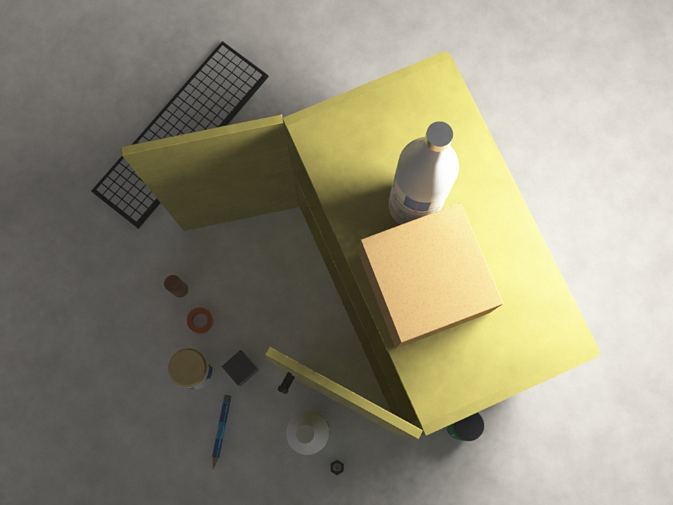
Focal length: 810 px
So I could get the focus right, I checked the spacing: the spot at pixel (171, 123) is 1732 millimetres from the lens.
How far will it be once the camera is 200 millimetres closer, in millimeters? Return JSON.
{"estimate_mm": 1532}
